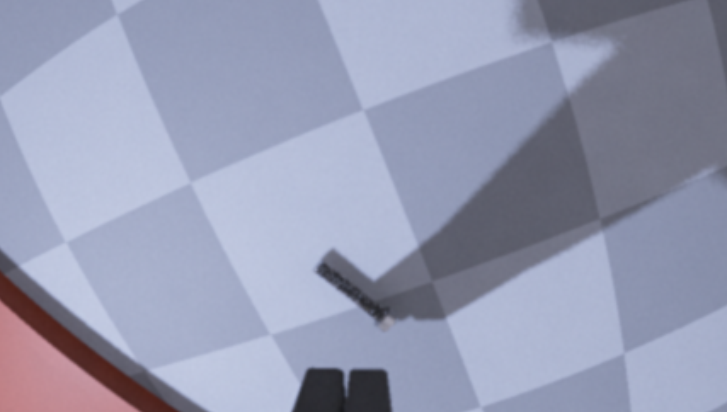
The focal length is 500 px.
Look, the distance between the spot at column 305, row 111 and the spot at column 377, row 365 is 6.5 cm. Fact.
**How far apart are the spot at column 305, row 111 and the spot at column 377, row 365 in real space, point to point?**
6.5 cm.

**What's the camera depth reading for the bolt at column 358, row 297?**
11.1 cm.

